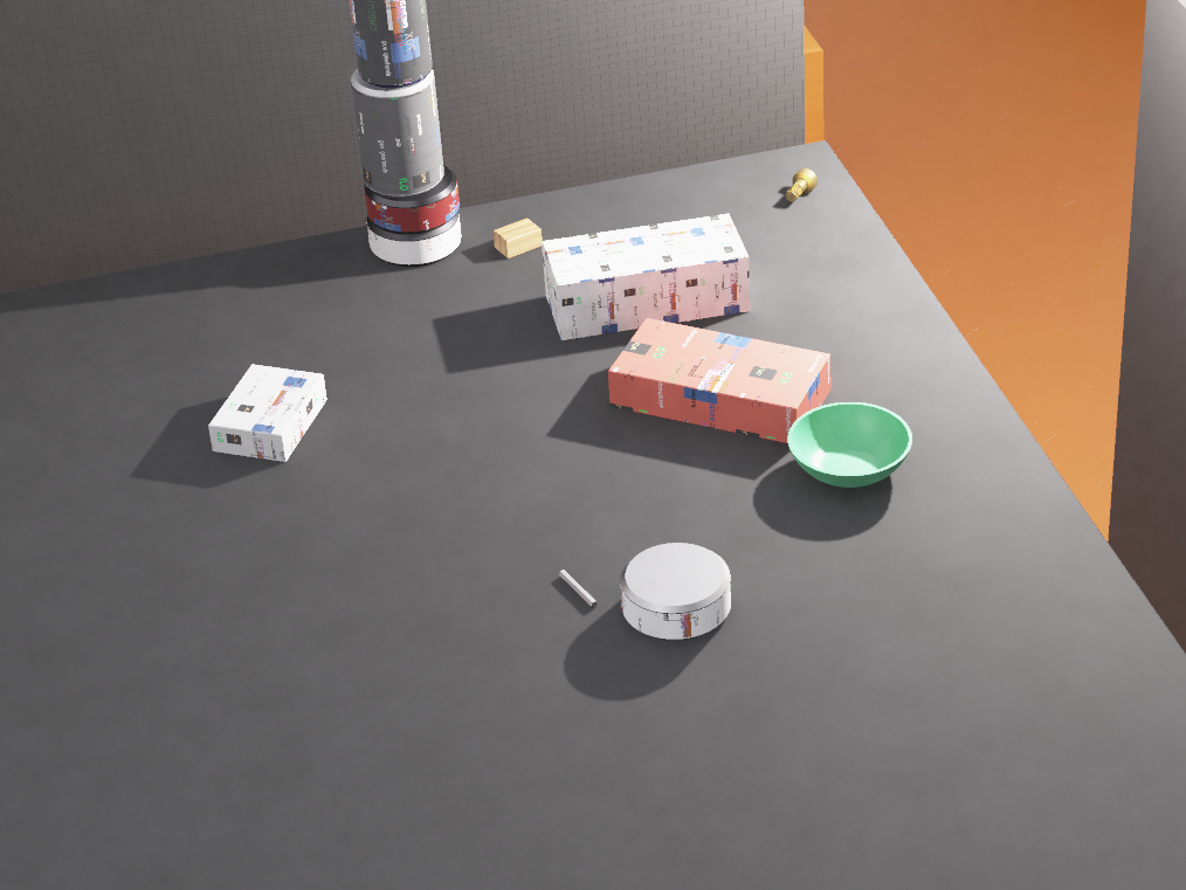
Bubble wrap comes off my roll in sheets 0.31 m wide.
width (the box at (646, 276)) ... 0.09 m
